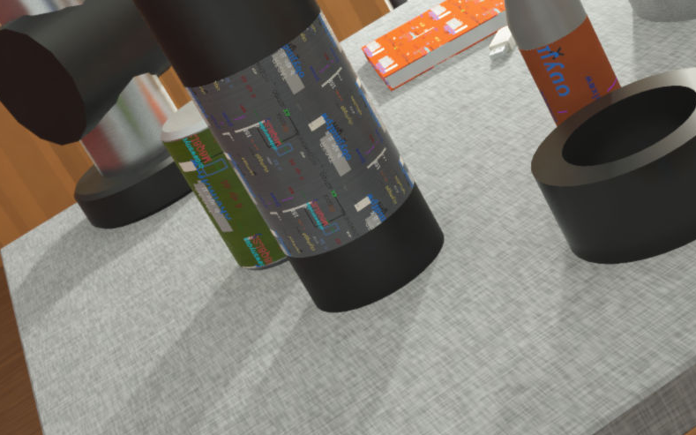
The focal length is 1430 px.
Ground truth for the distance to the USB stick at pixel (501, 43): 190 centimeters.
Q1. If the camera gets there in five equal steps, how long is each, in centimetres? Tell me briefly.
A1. That comes to 38 centimeters.

